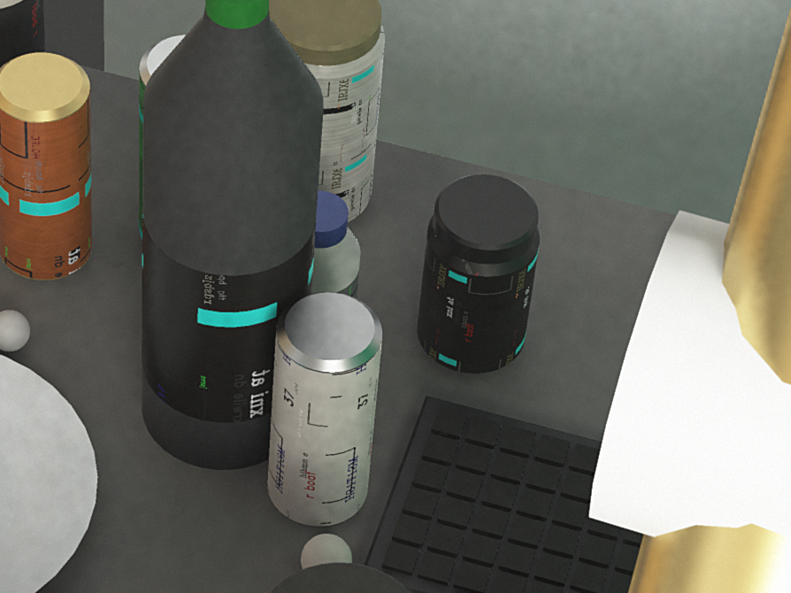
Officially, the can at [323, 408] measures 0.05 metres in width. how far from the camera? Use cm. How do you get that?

Physical size = 5.0 cm (your figure)
Edges: (271, 406), (374, 412)
Apparent size = √((374 − 271)² + (412 − 406)²) = 103 px
Focal length ≈ 2950 px
Depth = focal length × physical size ÷ apparent size = 2950 × 5.0 ÷ 103 = 143.2 cm
